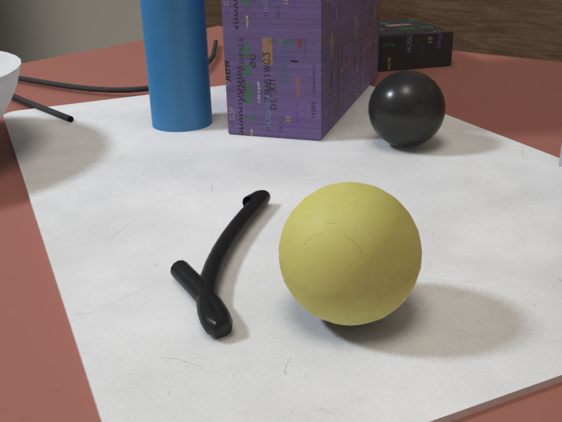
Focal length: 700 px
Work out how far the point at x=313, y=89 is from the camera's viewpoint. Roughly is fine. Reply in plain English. Maybe 15 in.
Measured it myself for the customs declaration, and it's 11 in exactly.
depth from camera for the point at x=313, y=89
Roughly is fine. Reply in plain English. 11 in from the camera.
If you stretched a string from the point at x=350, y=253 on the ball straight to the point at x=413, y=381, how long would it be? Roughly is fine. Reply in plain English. It comes to 1 in.
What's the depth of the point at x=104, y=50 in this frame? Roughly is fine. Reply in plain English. The camera is 20 in from the point at x=104, y=50.
